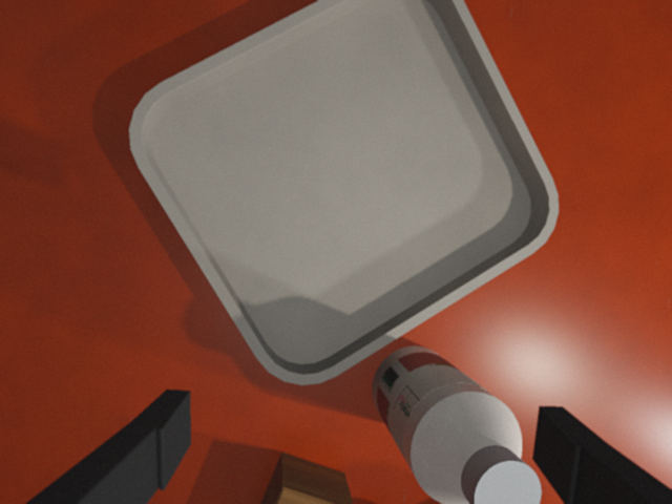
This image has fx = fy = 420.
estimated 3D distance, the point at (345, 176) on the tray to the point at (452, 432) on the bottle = 6.6 inches
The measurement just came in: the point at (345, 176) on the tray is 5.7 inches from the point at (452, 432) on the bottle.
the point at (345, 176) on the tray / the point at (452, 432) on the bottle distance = 5.7 inches
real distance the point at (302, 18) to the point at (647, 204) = 9.8 inches
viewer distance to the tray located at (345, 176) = 9.6 inches
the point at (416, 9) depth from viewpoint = 9.6 inches
